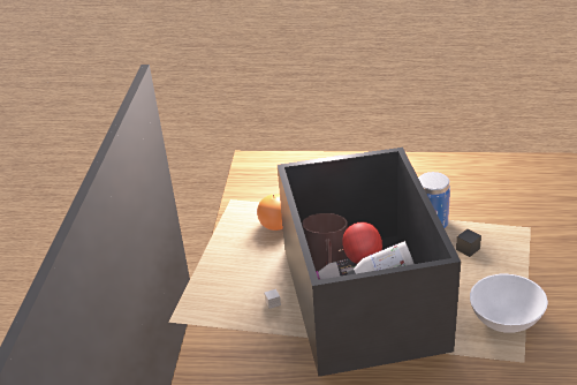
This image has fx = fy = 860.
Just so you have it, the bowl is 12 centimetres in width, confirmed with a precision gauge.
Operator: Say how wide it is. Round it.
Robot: 12 centimetres
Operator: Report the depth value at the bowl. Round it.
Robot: ~143 centimetres
